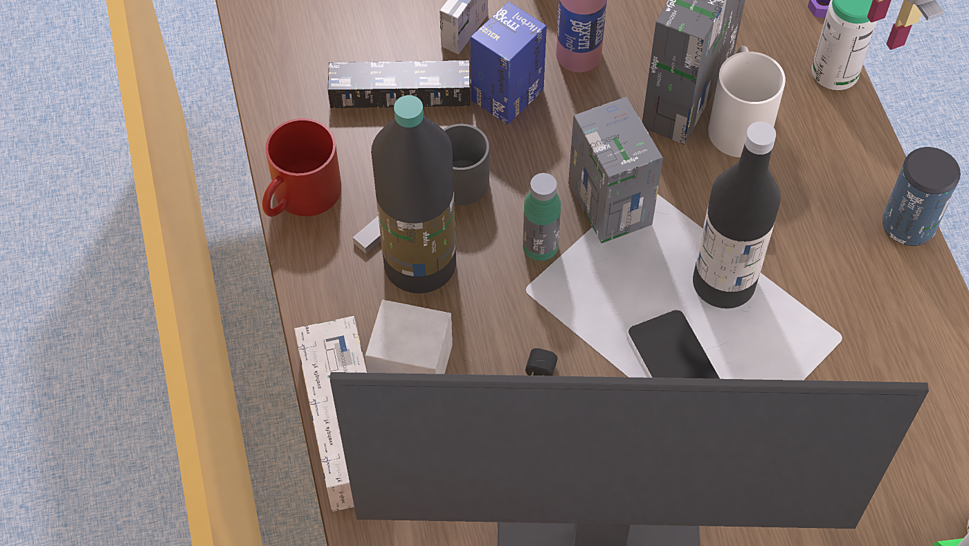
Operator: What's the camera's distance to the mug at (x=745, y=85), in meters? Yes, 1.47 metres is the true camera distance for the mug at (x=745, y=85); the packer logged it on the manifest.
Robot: 1.47 metres
